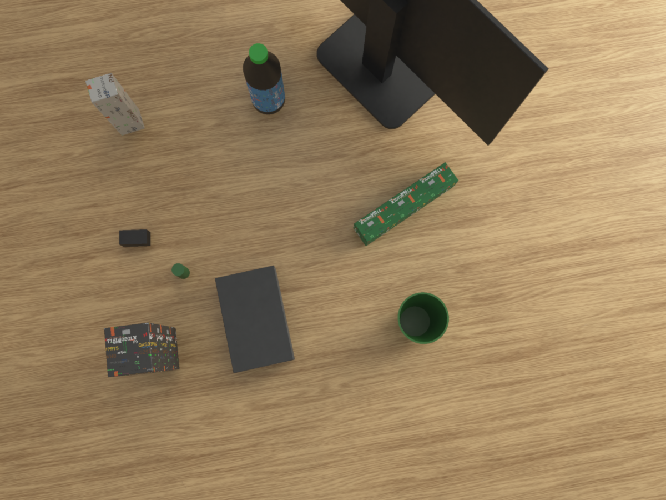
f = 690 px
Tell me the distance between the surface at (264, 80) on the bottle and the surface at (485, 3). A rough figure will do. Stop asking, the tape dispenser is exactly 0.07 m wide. Around 0.49 m.
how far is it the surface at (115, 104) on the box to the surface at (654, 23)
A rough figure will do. Around 1.02 m.
